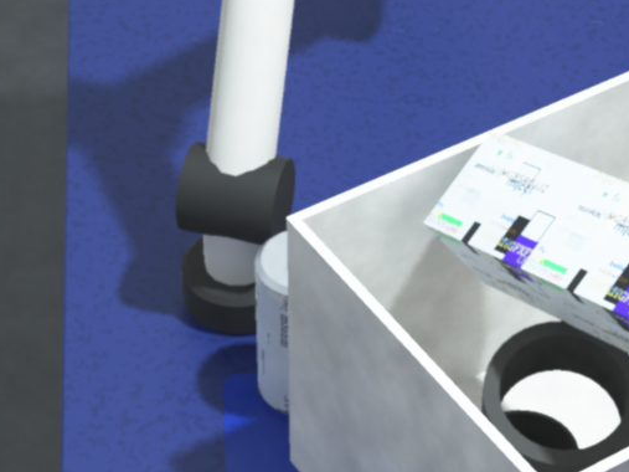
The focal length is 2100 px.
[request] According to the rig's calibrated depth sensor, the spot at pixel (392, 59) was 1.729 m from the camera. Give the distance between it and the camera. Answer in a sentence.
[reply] It's 1.729 m away.
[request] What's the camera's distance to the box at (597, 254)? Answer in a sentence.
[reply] That's 1.181 m.
